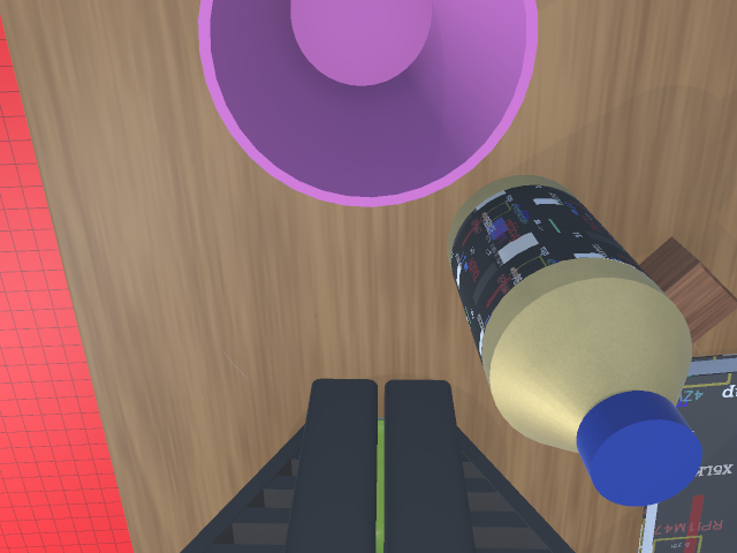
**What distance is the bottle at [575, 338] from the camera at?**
0.204m.

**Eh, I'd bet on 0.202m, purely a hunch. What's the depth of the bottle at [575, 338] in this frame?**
0.204m.

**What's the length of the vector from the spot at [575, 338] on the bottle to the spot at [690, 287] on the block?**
0.125m.

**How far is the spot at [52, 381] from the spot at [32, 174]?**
0.42m.

